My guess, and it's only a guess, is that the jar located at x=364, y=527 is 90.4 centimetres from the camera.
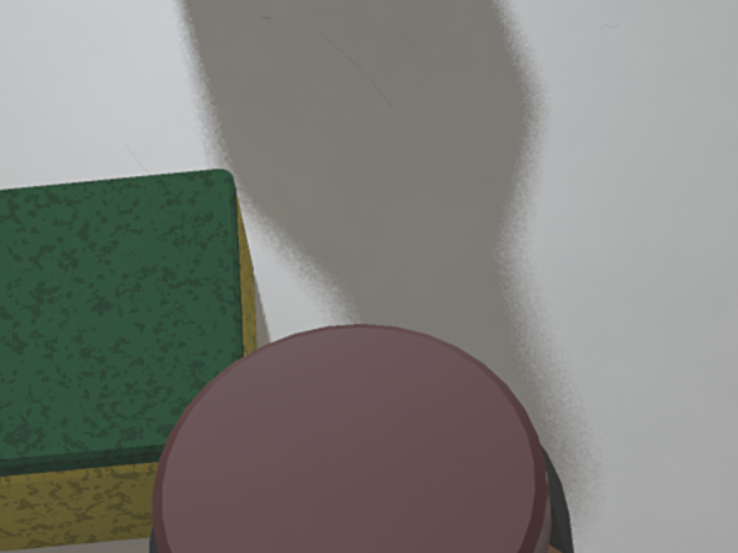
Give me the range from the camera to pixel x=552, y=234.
approximately 102 centimetres
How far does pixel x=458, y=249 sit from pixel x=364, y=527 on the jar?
approximately 18.2 centimetres
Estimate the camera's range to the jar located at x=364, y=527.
approximately 84.6 centimetres
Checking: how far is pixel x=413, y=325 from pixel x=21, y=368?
approximately 8.7 centimetres
